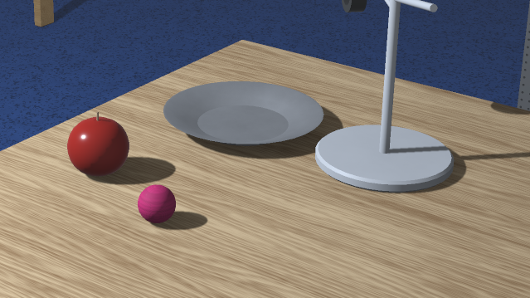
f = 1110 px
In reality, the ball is 38 mm wide.
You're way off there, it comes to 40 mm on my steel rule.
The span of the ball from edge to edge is 40 mm.
